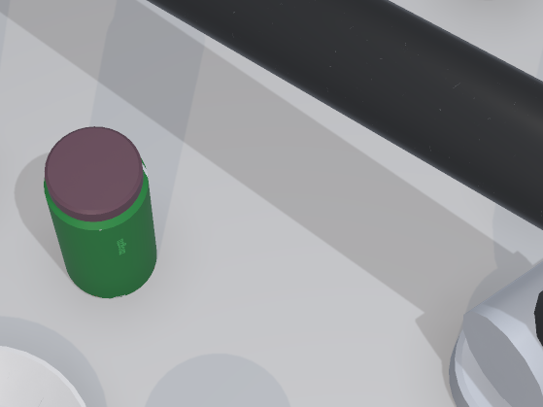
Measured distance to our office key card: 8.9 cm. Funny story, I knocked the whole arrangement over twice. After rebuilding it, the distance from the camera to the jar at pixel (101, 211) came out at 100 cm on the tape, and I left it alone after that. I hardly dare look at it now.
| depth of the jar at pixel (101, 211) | 100 cm |
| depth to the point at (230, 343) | 114.6 cm |
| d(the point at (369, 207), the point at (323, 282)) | 7.9 cm |
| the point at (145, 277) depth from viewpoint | 114.7 cm |
